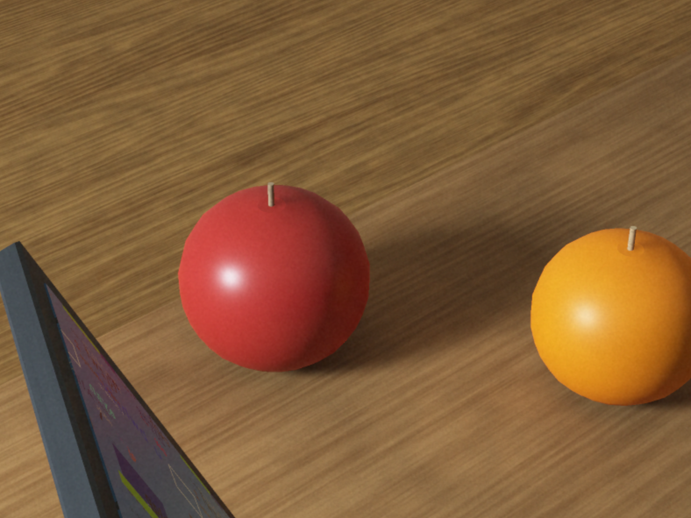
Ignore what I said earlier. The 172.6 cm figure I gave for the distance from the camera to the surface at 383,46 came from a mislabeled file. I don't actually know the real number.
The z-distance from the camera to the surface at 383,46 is 261.5 cm.
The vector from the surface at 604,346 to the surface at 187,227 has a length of 162.9 cm.
